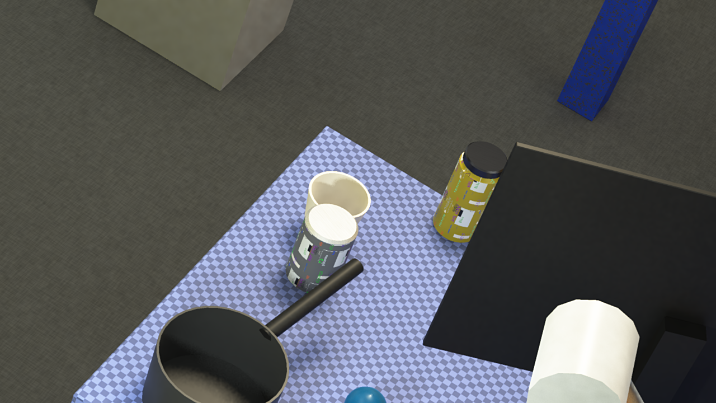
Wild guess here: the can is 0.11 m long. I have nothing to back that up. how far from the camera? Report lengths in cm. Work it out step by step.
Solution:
Physical size ≈ 12.6 cm
Edges: (304, 291), (338, 206)
Size in pixels = √((338 − 304)² + (291 − 206)²) = 92 px
Focal length ≈ 2220 px
Depth = focal length × physical size ÷ size in pixels = 2220 × 12.6 ÷ 92 = 304.0 cm
